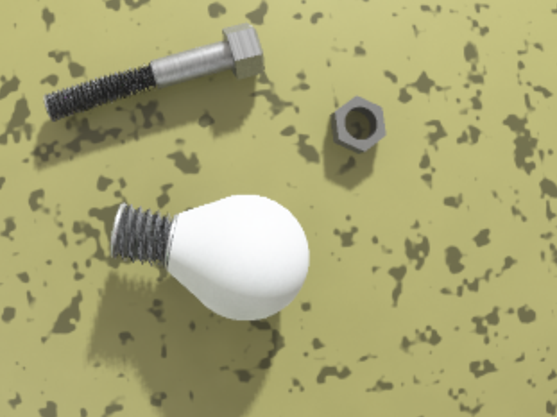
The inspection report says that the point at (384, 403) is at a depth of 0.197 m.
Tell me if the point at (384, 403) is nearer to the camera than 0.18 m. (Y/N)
N

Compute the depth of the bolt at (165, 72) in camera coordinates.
It's 0.178 m away.

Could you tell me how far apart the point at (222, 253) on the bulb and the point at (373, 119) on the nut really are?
I get 0.07 m.

